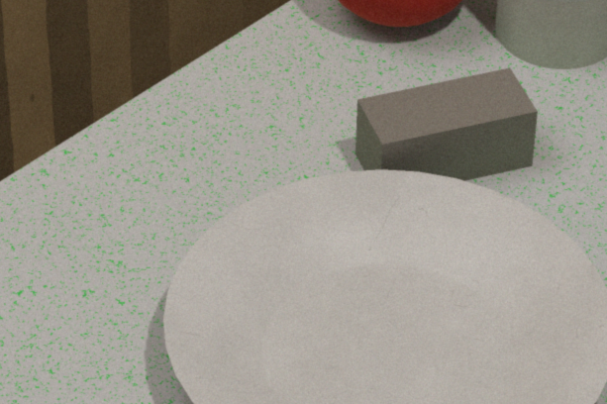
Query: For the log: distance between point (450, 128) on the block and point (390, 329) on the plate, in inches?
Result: Roughly 4.1 inches
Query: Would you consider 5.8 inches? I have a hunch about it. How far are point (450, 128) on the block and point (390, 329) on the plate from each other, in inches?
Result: Roughly 4.1 inches
